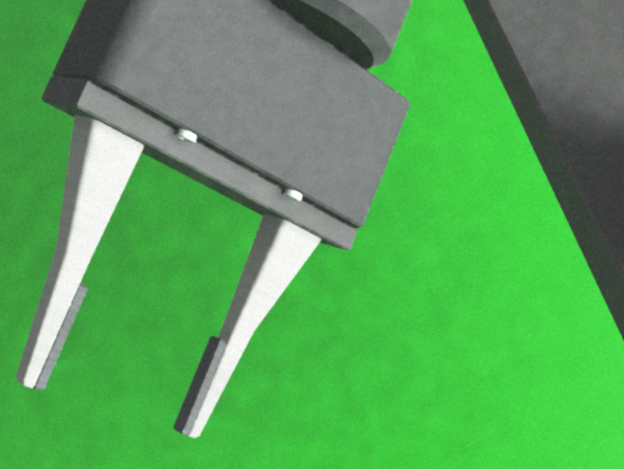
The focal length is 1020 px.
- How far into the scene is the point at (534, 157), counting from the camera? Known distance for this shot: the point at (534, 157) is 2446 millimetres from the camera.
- 2446 millimetres
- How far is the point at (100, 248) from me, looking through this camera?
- ~2227 millimetres
